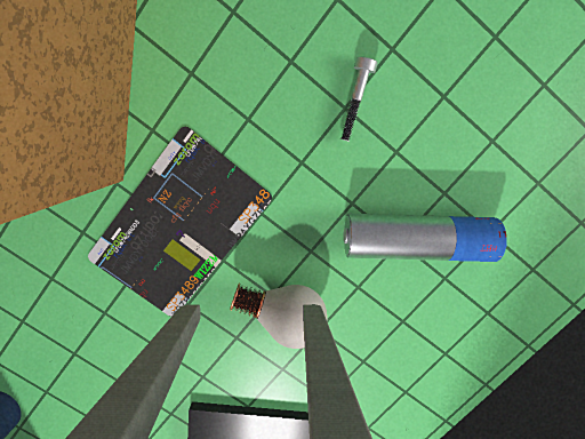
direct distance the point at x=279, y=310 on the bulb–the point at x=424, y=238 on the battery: 7 cm
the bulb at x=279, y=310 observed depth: 17 cm
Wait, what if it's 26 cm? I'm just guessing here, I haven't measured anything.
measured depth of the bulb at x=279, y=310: 17 cm
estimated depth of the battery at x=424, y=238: 16 cm
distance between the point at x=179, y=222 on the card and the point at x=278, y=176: 5 cm
